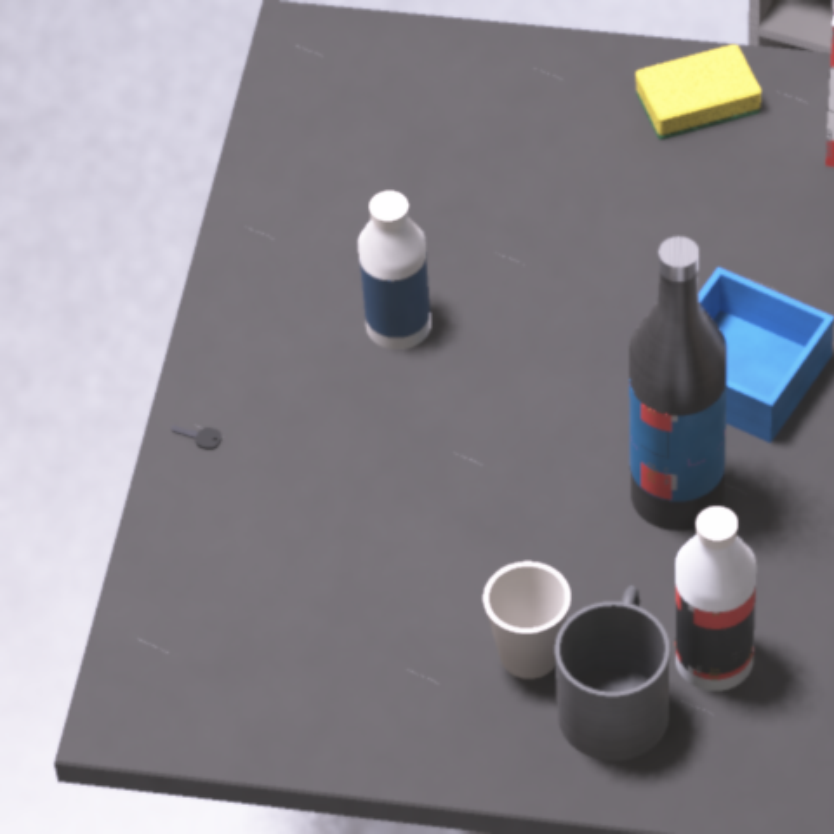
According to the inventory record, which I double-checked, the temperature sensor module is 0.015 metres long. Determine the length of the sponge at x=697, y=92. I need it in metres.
0.1
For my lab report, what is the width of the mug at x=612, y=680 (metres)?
0.08
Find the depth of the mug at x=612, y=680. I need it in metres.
3.03
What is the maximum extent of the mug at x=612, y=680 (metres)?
0.12
